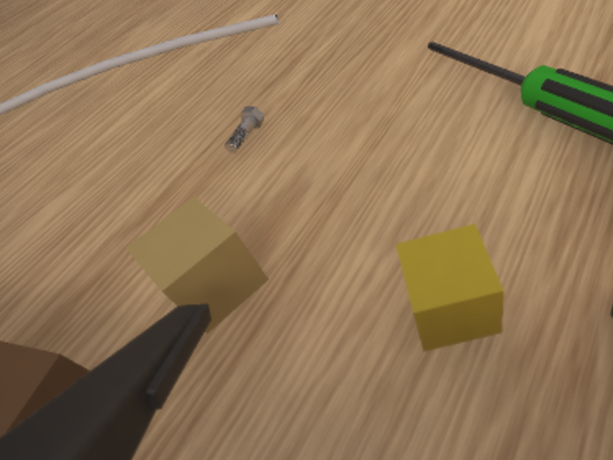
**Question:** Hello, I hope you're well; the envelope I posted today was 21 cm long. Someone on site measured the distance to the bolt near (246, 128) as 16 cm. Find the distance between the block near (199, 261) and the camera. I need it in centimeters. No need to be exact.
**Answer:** Approximately 10 cm.

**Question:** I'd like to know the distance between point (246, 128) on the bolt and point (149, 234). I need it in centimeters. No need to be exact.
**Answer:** Approximately 6 cm.

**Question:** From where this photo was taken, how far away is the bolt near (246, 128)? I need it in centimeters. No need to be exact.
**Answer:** 16 cm.

